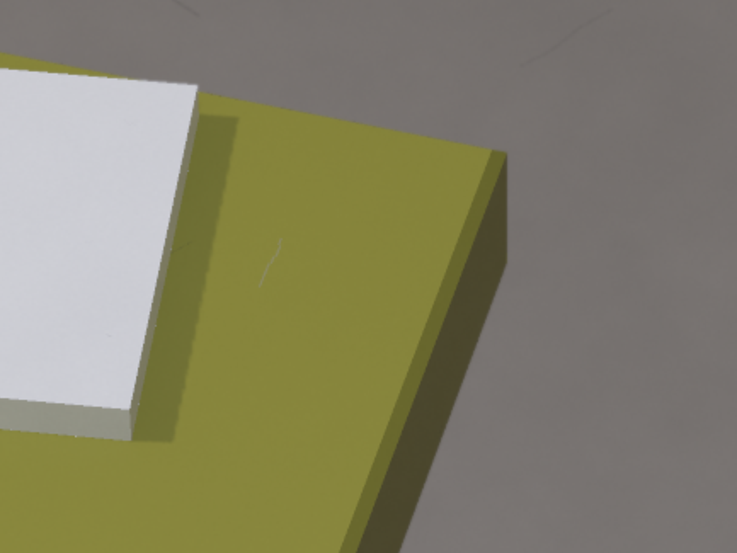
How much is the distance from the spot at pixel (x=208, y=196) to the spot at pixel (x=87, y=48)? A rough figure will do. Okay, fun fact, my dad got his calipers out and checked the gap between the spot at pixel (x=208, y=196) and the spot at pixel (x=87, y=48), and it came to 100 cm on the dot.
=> 100 cm
